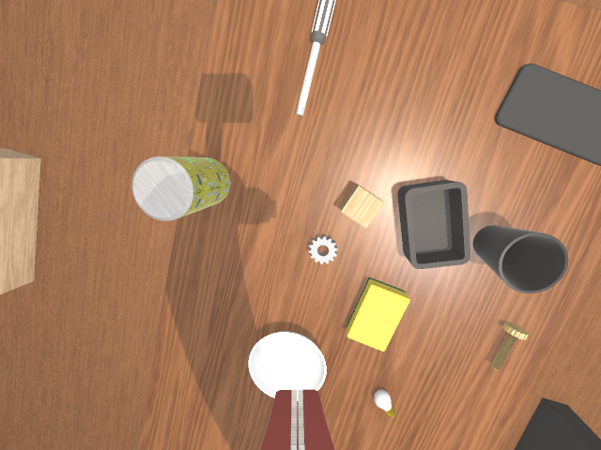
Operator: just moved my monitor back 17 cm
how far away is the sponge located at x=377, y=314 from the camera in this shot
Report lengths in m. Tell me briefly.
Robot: The z-distance from the camera to the sponge located at x=377, y=314 is 0.408 metres.
